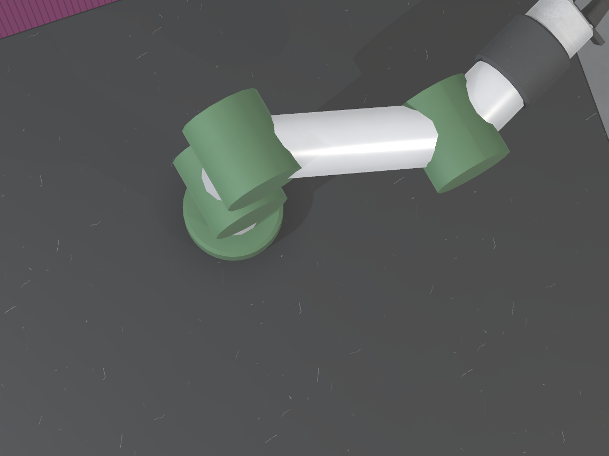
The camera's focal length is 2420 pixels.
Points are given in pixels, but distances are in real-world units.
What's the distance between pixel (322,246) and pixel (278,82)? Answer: Estimated: 0.6 feet.
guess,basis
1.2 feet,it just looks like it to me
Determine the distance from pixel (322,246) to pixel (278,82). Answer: 0.6 feet
